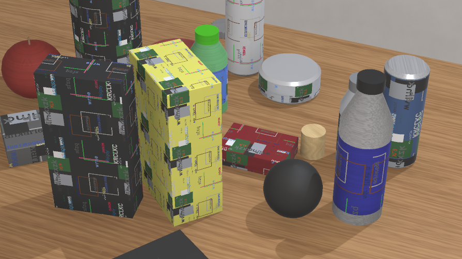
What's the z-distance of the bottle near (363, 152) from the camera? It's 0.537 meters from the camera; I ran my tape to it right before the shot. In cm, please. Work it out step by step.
Distance from the camera = 53.7 cm (your figure)
Answer: 53.7 cm
